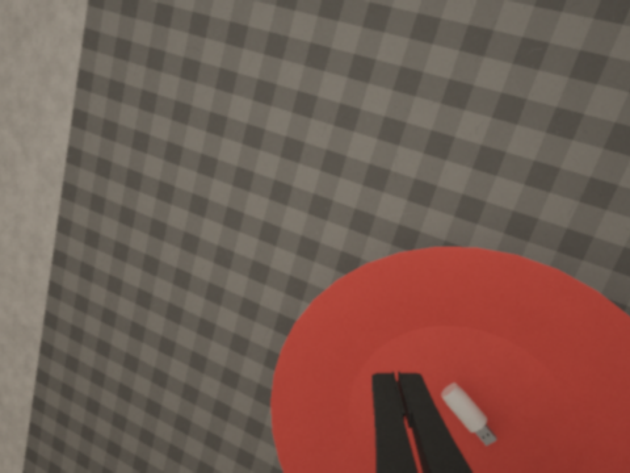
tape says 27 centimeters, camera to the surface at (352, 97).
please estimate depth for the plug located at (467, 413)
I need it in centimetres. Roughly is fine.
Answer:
26
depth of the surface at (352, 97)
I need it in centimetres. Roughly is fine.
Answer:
27
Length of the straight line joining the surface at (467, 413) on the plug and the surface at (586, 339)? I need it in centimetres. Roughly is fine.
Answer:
8
